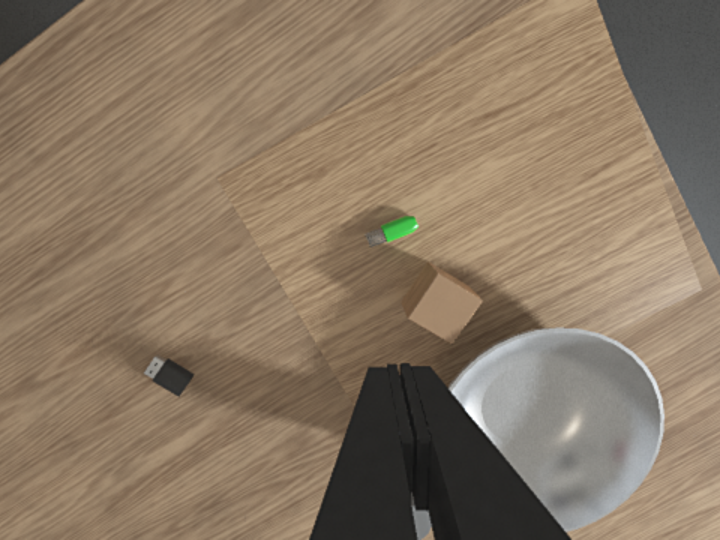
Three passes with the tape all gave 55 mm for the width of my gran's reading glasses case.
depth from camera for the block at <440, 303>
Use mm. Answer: The depth is 372 millimeters.
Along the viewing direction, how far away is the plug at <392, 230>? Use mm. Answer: The camera is 386 millimeters from the plug at <392, 230>.
